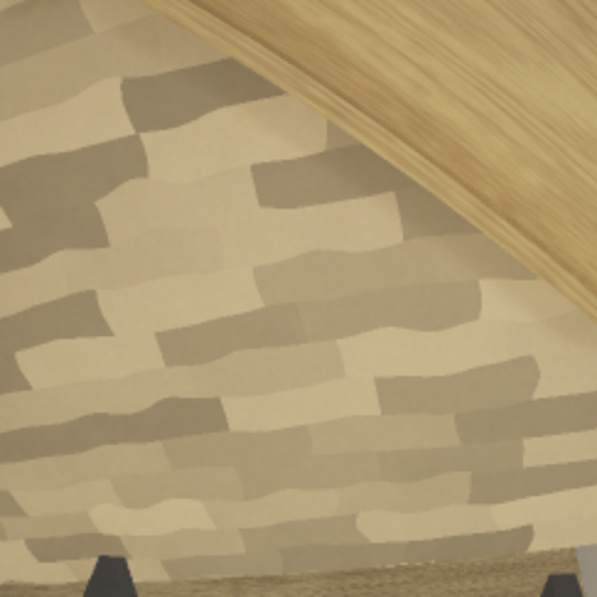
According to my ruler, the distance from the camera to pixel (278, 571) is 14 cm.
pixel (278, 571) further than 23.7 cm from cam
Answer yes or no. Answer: no
